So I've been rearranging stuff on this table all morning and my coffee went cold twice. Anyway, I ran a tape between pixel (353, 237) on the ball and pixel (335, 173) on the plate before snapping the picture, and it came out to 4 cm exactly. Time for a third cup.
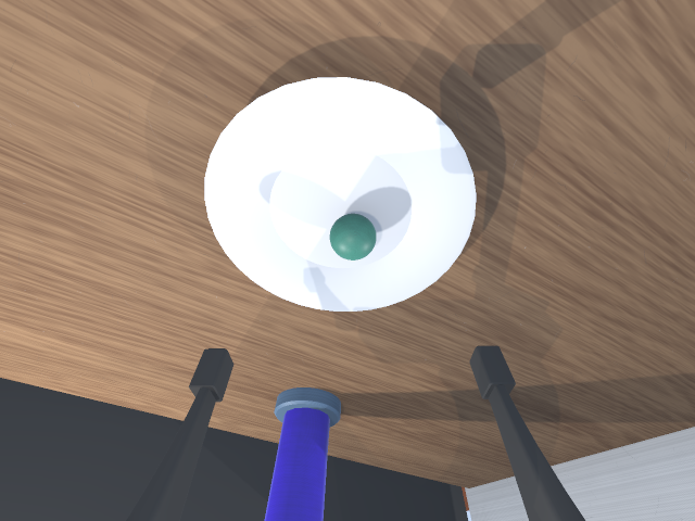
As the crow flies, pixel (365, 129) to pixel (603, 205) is 16 cm.
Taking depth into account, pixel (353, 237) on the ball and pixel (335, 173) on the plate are 4 cm apart.
